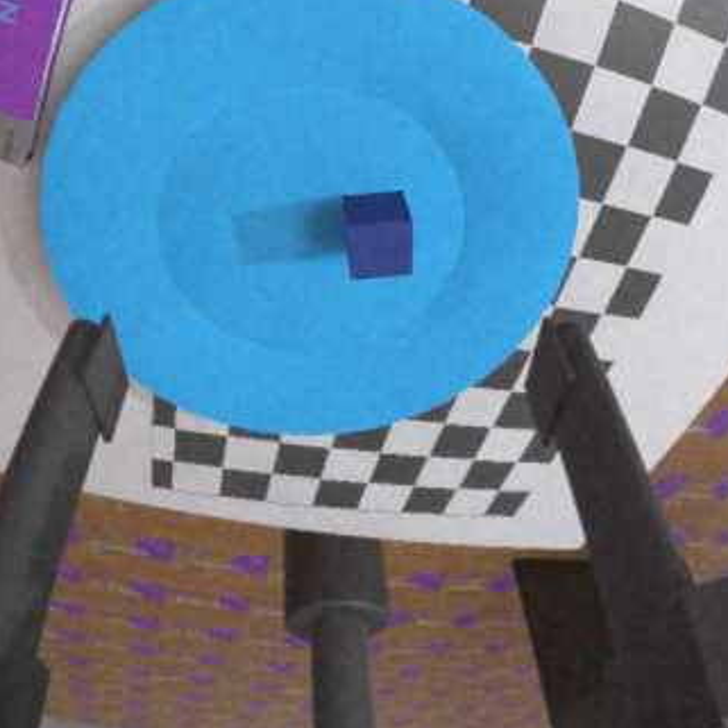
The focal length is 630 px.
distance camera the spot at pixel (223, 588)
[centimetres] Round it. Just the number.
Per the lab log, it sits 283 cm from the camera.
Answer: 283
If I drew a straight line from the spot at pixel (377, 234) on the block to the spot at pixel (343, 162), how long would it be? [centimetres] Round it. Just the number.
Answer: 5
